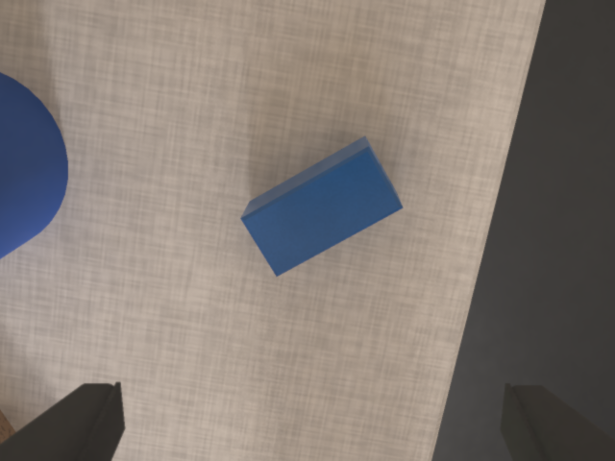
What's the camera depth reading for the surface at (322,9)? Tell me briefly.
Close to 22.7 cm.
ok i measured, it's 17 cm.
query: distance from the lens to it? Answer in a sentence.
It's 17 cm, as stated.
